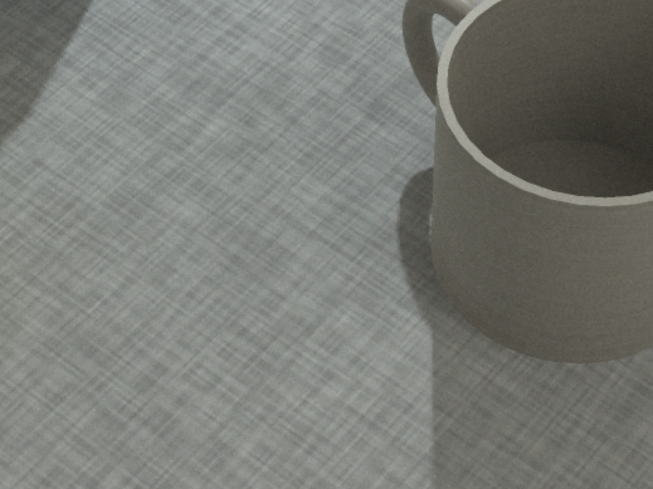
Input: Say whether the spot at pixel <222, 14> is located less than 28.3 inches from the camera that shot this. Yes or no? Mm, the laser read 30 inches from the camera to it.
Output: no
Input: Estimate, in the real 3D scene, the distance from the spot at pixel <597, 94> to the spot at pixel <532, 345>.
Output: 4.3 inches
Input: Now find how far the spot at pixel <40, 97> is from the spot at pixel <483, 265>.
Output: 8.6 inches
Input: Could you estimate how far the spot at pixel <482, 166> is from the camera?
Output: 23 inches
